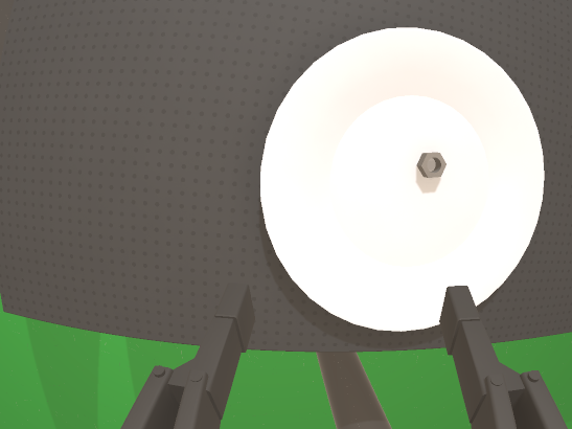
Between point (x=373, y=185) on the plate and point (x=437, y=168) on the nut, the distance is 5.4 centimetres.
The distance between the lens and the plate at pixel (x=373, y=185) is 27.7 centimetres.
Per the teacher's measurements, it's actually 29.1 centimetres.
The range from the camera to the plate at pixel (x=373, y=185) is 29.1 centimetres.
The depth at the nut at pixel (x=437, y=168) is 28.5 centimetres.
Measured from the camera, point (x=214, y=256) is 30 centimetres away.
